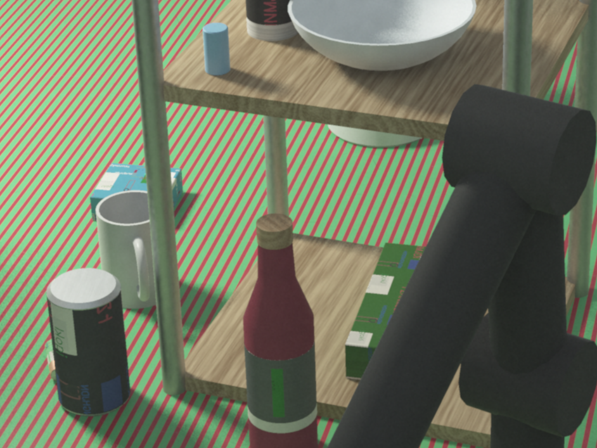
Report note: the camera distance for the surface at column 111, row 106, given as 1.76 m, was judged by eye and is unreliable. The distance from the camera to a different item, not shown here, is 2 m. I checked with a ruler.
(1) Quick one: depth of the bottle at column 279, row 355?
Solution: 1.6 m
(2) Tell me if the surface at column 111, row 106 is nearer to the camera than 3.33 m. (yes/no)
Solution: Yes
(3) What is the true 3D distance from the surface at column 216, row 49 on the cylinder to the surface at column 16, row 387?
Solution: 0.39 m
